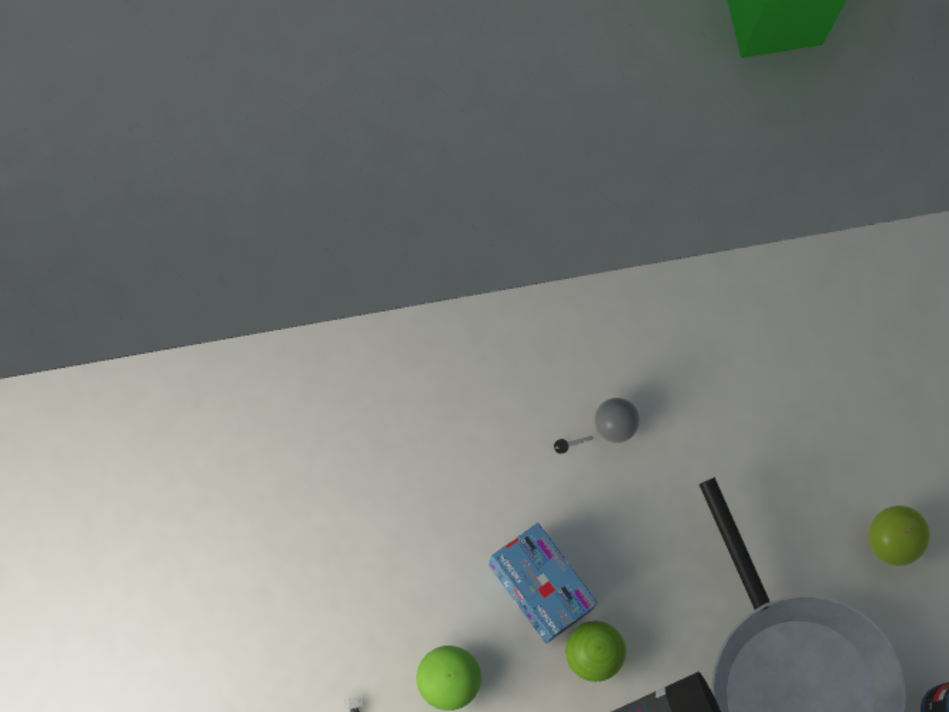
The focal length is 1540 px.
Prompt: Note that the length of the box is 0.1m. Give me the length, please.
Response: I'll go with the given 0.1m.

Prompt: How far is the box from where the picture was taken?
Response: 1.5m from the camera.

